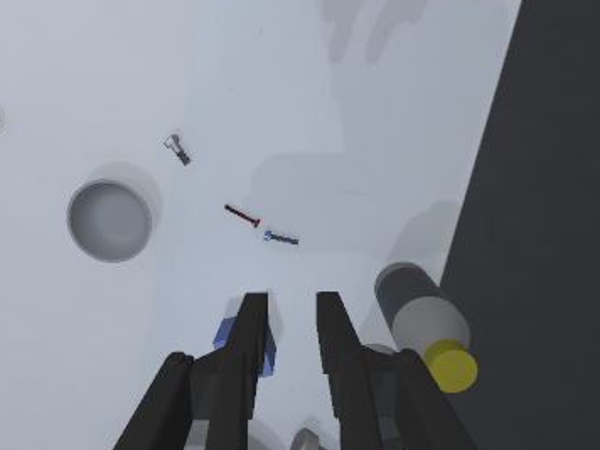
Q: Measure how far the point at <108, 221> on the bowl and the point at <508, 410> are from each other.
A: 127 cm
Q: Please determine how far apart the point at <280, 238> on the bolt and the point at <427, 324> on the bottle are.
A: 15 cm
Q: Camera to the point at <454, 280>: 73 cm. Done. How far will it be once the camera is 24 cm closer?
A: 49 cm
